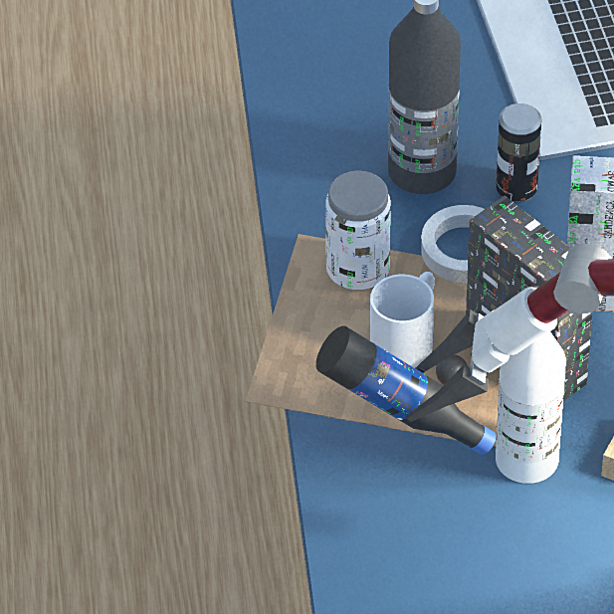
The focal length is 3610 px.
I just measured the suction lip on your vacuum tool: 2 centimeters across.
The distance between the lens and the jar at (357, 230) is 439 centimeters.
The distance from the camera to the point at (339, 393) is 438 centimeters.
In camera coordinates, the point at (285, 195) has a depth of 459 centimeters.
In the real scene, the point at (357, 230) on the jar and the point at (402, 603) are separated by 49 centimeters, point to point.
